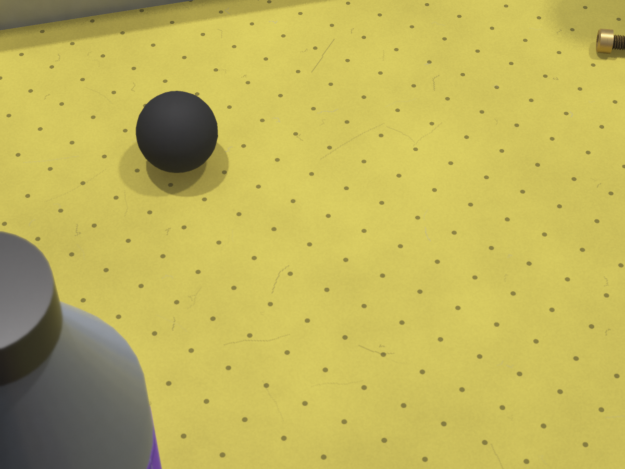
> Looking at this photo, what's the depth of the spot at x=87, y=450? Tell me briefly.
Somewhere near 11.5 inches.
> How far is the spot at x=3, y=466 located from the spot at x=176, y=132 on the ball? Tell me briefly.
approx 7.9 inches
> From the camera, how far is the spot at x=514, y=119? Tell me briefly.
20 inches or so.
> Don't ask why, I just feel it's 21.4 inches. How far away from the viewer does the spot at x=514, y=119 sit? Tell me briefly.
20 inches.
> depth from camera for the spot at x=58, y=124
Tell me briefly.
The camera is 19.9 inches from the spot at x=58, y=124.
